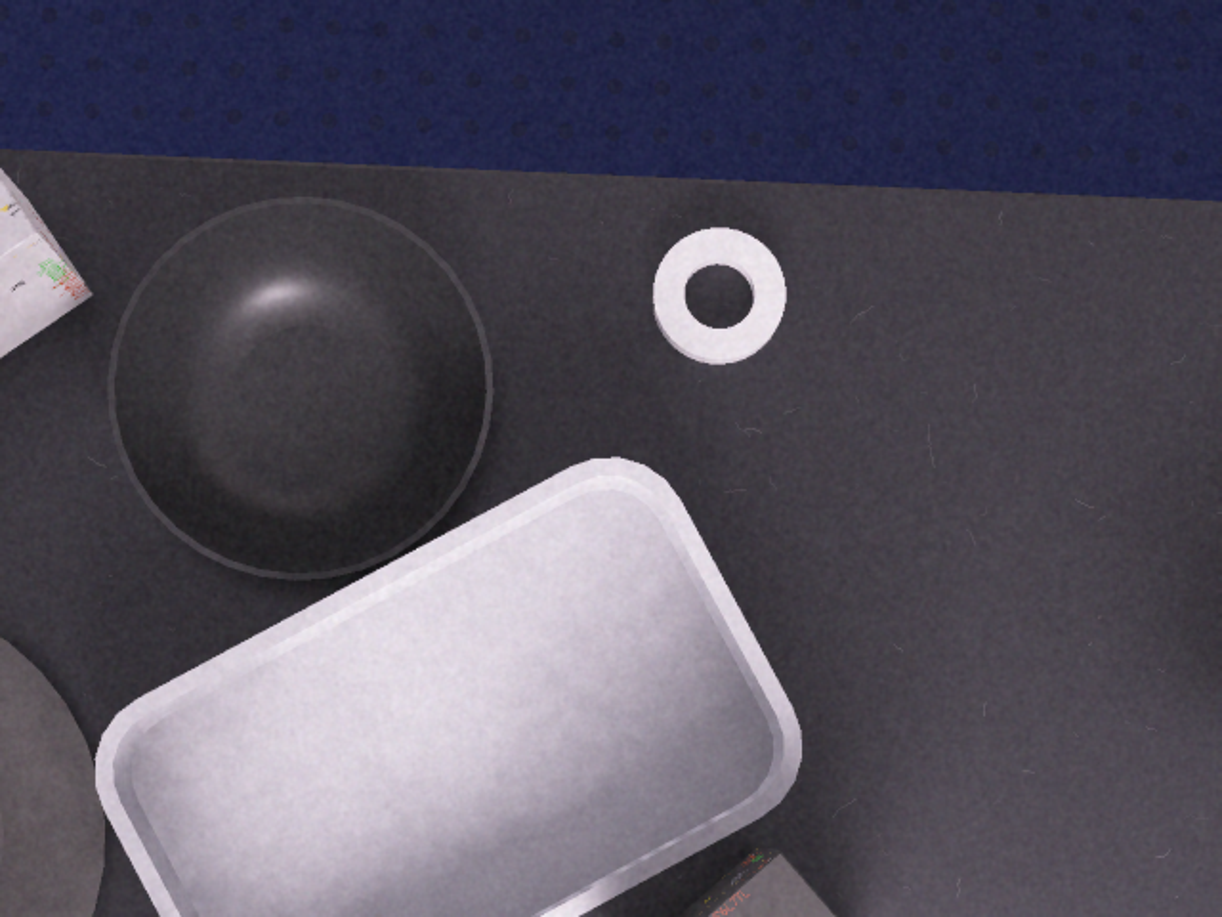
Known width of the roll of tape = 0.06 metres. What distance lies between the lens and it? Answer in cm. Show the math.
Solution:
Actual size ≈ 6.0 cm (your figure)
Opposite edges: (671, 342), (765, 248)
Size in the image = sqrt((765 - 671)^2 + (342 - 248)^2) = 133 px
Focal length ≈ 4070 px
Depth = focal length * actual size / size in the image = 4070 * 6.0 / 133 = 183.6 cm
